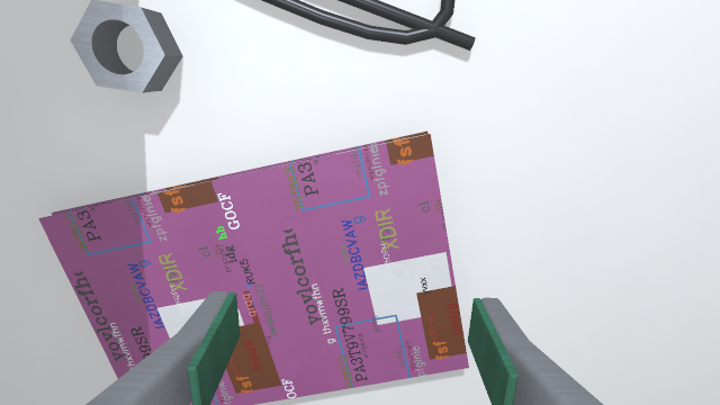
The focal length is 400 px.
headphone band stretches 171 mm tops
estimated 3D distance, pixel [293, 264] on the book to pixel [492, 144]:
132 mm
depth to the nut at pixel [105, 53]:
200 mm
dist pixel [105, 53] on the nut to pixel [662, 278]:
339 mm
